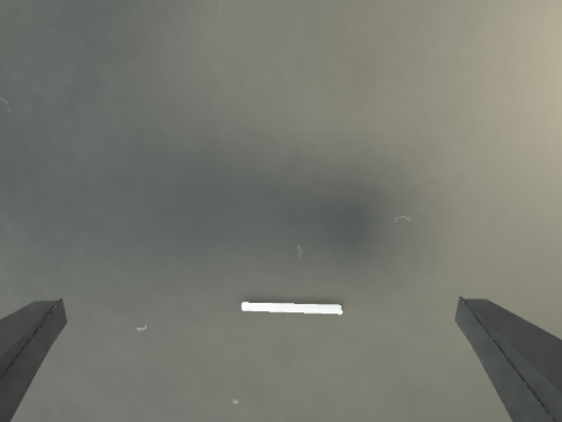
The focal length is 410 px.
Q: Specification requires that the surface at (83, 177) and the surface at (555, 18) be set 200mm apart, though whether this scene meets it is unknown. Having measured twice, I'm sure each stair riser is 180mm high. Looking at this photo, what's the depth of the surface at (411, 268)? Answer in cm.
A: 13.8 cm
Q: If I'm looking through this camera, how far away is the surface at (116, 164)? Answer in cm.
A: 15.7 cm
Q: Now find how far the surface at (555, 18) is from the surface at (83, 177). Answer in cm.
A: 16.5 cm
